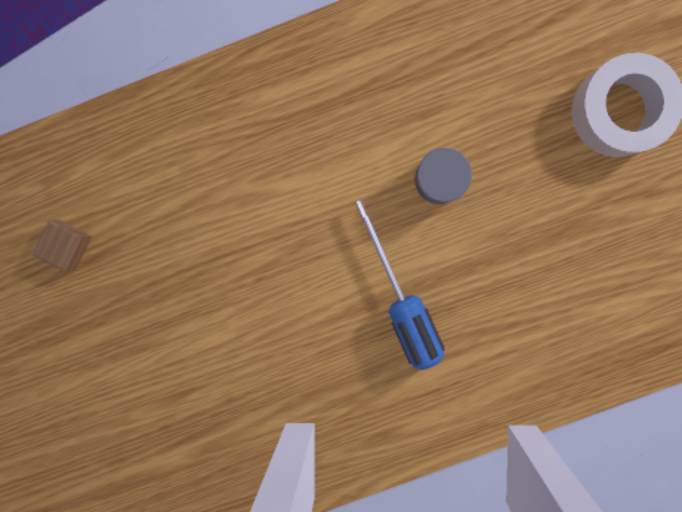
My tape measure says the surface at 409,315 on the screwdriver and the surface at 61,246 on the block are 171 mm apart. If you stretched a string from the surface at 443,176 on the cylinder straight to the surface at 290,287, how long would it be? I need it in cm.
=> 9.3
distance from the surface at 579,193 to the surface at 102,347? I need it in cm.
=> 25.2
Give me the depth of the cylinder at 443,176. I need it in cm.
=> 21.6
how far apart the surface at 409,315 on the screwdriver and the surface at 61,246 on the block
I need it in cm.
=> 17.1
